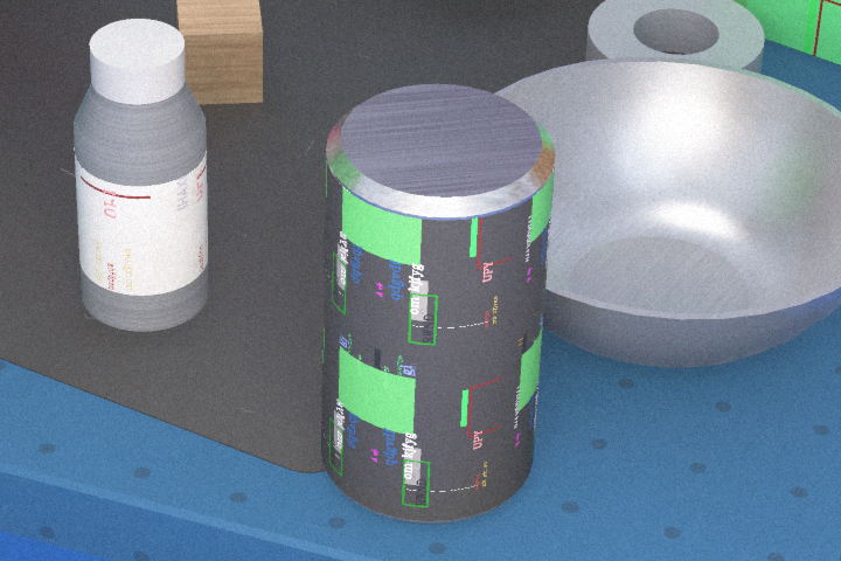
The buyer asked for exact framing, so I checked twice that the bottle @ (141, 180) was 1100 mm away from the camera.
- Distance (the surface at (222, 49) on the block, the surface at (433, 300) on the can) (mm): 307
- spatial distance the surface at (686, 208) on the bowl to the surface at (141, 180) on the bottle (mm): 244
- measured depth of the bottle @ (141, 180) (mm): 1100
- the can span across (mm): 78
